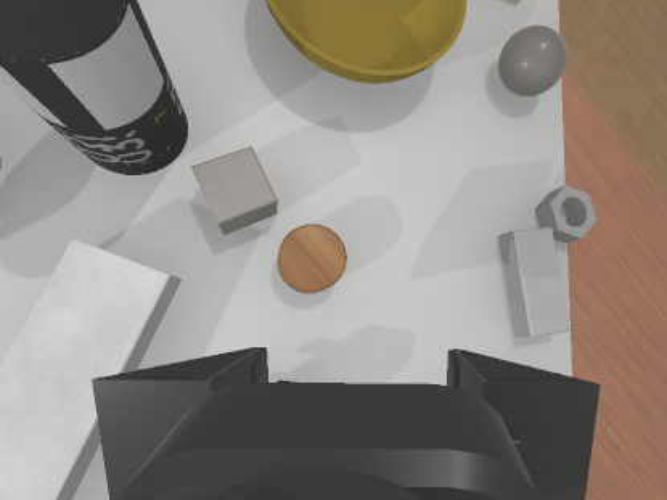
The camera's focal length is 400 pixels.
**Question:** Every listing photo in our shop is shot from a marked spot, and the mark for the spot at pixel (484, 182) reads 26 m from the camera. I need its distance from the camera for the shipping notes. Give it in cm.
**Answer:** I think there's been a mix-up: it looks like 25.9 cm, not 26 m.

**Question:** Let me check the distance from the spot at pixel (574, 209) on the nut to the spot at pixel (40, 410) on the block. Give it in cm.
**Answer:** About 31 cm

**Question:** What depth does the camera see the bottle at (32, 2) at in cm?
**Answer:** About 11.4 cm

